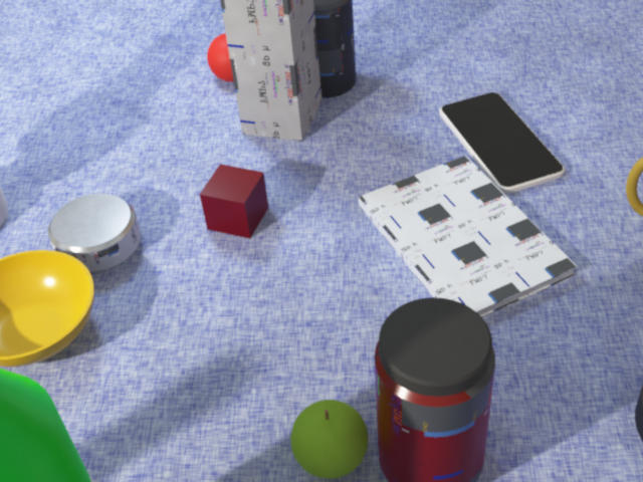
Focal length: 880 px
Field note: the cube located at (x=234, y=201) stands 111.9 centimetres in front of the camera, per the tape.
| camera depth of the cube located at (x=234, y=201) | 111.9 centimetres |
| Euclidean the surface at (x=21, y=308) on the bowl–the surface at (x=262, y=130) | 43.3 centimetres |
